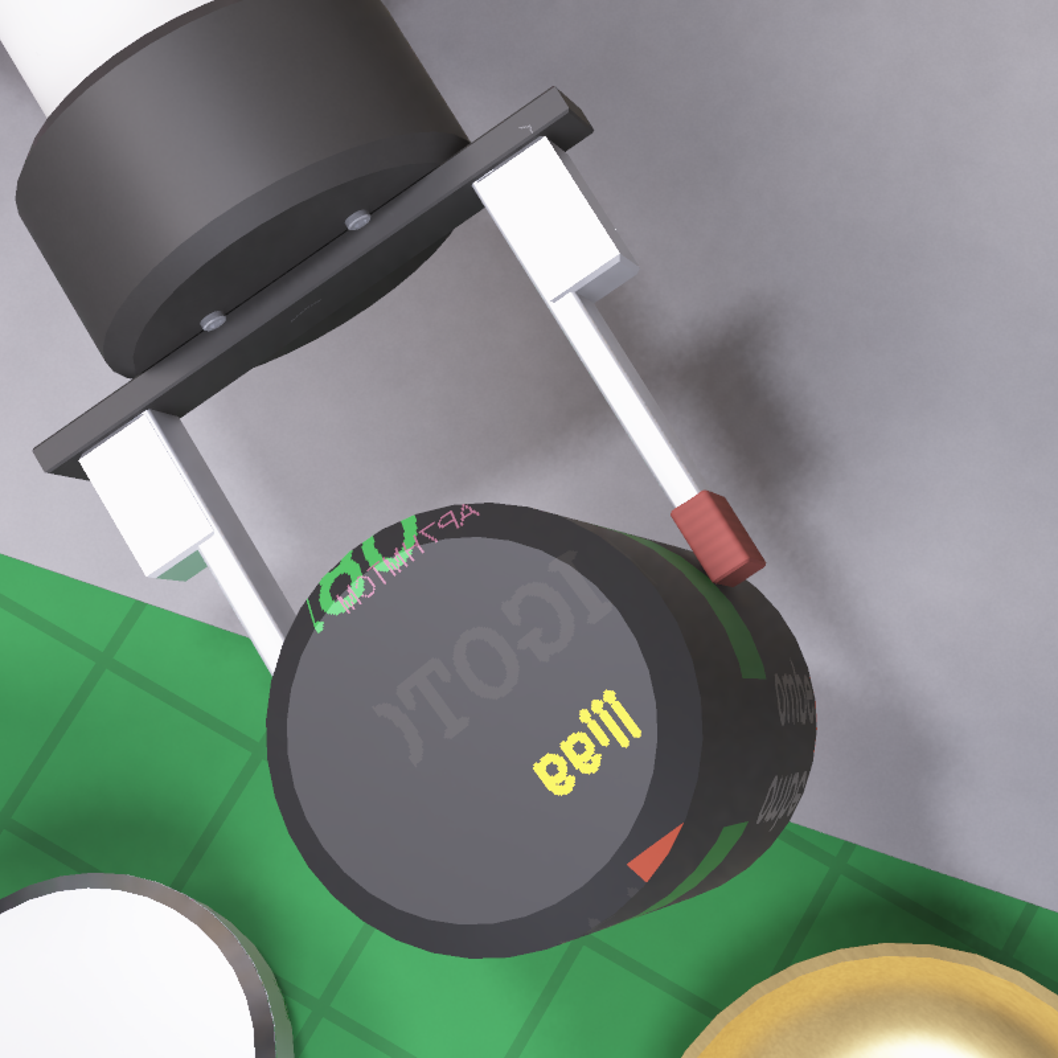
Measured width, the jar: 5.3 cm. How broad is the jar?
5.3 cm
